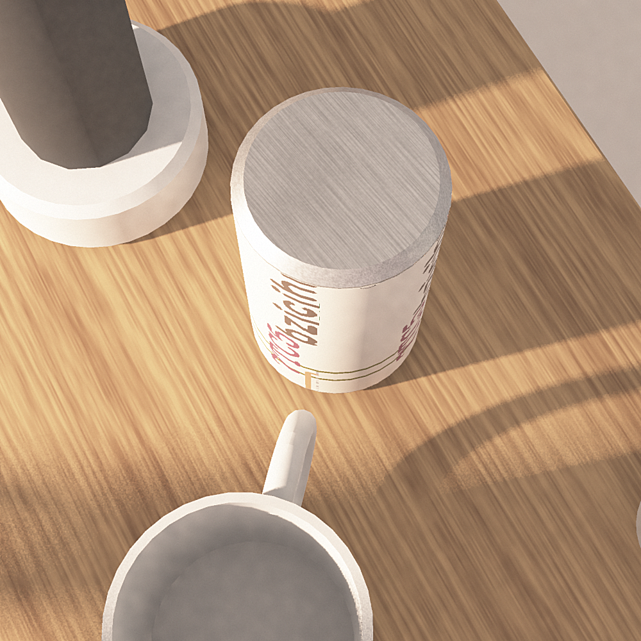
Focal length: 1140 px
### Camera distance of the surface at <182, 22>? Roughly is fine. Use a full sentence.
The z-distance from the camera to the surface at <182, 22> is 49 centimetres.

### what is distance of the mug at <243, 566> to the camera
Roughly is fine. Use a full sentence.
The distance between the lens and the mug at <243, 566> is 41 centimetres.

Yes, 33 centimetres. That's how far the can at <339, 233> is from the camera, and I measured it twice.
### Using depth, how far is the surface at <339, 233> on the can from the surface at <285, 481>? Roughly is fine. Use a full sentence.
The segment joining the surface at <339, 233> on the can and the surface at <285, 481> has a length of 8 centimetres.

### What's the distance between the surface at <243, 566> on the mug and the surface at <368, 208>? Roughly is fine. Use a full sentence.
The 3D distance between the surface at <243, 566> on the mug and the surface at <368, 208> comes to 15 centimetres.

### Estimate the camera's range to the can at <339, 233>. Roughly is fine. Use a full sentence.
The can at <339, 233> sits 33 centimetres from the camera.

